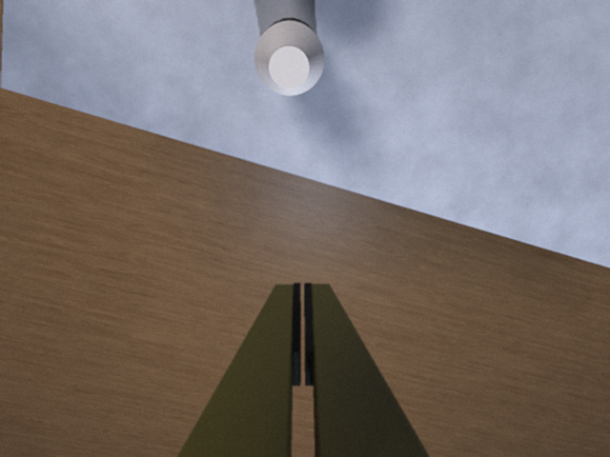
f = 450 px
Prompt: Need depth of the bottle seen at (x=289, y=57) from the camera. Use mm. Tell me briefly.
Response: Roughly 332 millimetres from the viewpoint.

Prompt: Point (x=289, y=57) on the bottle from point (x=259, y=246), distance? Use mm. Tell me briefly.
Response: Around 998 millimetres.

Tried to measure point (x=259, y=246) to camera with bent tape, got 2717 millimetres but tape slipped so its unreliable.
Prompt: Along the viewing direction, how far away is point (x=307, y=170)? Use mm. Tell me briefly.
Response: Somewhere near 551 millimetres.

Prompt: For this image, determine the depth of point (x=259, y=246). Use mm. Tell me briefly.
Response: Roughly 1308 millimetres from the viewpoint.

